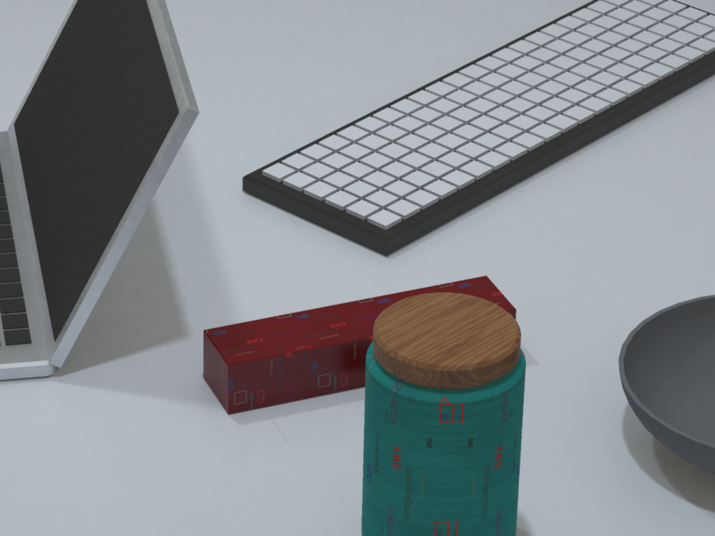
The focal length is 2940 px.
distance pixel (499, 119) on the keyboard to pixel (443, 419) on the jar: 0.5 m
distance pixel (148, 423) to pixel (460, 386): 0.3 m
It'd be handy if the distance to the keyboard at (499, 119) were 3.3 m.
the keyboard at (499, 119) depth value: 2.1 m
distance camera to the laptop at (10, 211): 1.9 m
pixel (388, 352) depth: 1.6 m
